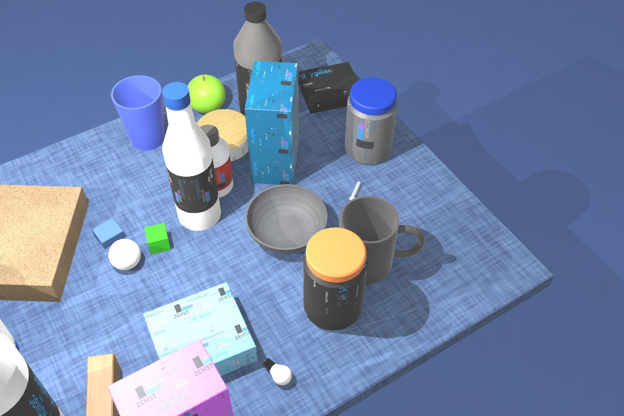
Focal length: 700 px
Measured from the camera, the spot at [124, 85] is 101.8 centimeters away.
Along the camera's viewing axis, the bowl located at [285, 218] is 97.7 centimeters out.
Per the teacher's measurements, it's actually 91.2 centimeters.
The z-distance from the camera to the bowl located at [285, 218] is 91.2 centimeters.
